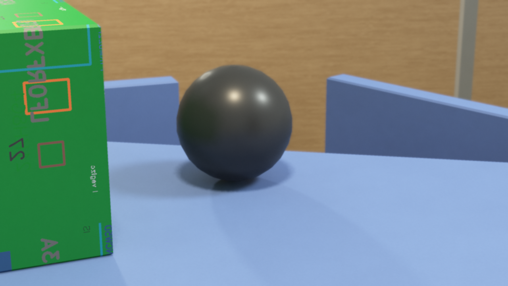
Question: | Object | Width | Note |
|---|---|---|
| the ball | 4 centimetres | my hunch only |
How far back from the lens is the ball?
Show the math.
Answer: Real size ≈ 4.1 cm
Opposite edges: (176, 122), (291, 122)
Size in pixels = 291 − 176 = 115 px
Focal length ≈ 870 px
Distance from the camera = focal length × real size / size in pixels = 870 × 4.1 / 115 = 31.0 cm
